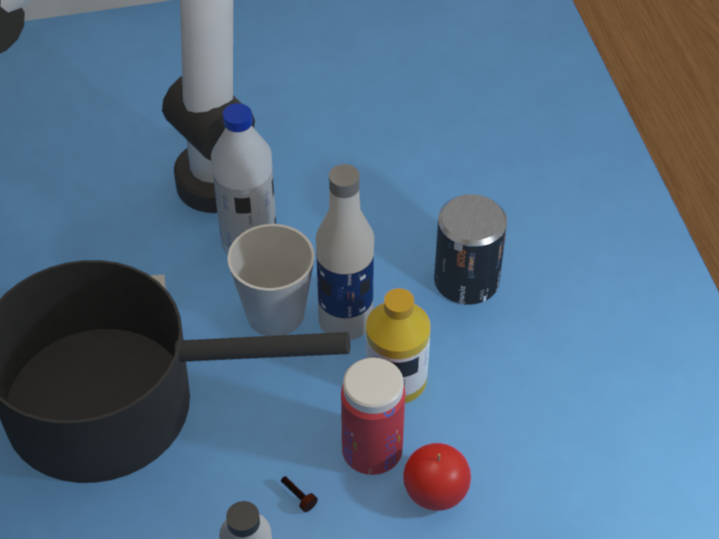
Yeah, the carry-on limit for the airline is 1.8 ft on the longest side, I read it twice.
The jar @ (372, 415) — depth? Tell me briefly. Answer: 4.3 ft or so.
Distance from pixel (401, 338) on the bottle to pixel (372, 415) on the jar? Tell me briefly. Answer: Roughly 0.3 ft.
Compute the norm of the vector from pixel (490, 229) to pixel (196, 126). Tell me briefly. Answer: approx 1.1 ft
